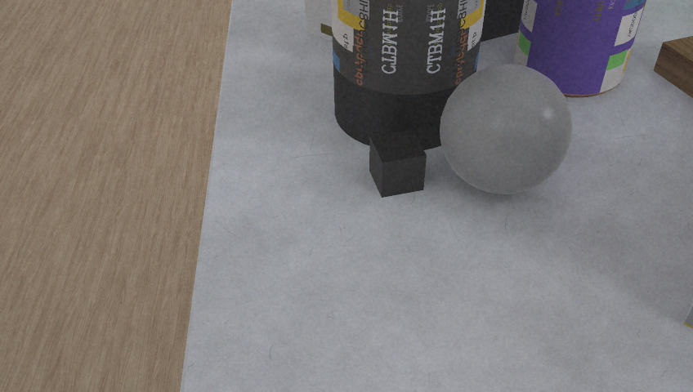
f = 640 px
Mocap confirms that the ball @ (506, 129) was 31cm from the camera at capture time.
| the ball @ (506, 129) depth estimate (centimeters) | 31 |
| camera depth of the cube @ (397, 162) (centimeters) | 34 |
